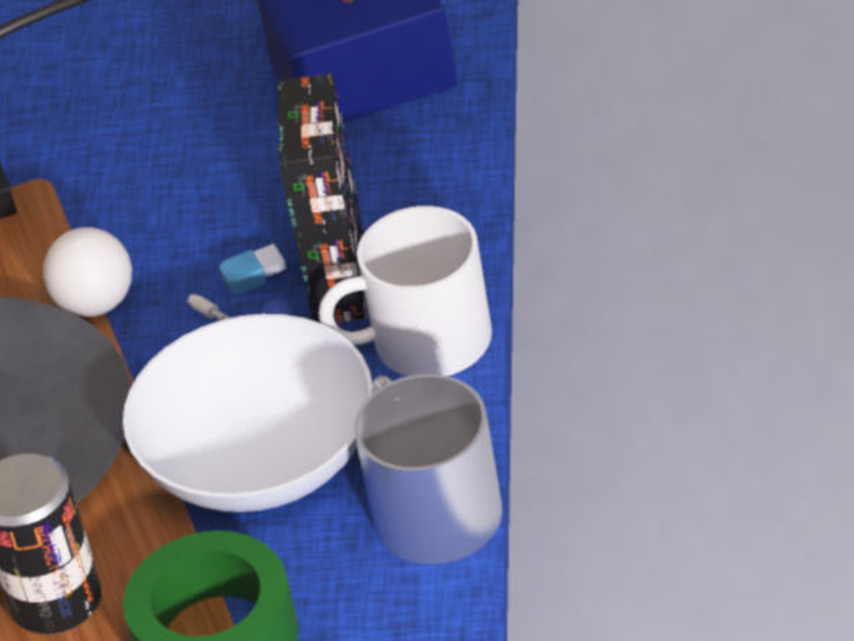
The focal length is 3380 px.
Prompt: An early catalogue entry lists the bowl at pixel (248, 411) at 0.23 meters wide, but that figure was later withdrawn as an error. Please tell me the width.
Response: 0.17 meters

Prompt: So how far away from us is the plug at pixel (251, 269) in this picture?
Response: 2.56 meters

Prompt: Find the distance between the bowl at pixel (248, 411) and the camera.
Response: 2.47 meters

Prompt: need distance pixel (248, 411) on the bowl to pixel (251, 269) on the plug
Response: 0.14 meters

